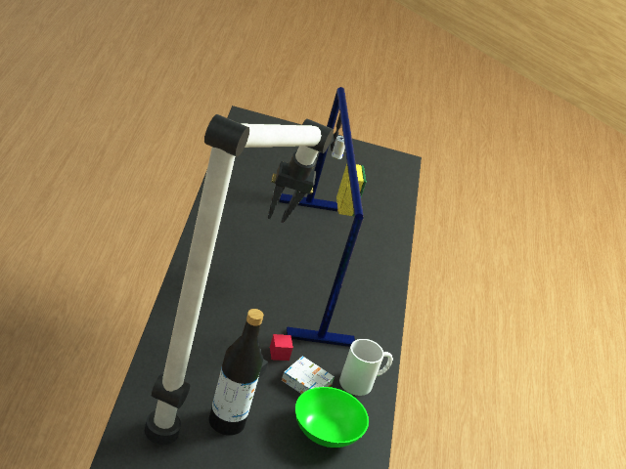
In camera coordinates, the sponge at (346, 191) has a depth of 2.59 m.
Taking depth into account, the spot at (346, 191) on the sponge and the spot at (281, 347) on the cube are 0.38 m apart.
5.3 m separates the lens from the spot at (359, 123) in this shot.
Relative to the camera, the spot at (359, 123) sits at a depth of 5.3 m.
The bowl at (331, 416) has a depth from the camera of 2.45 m.
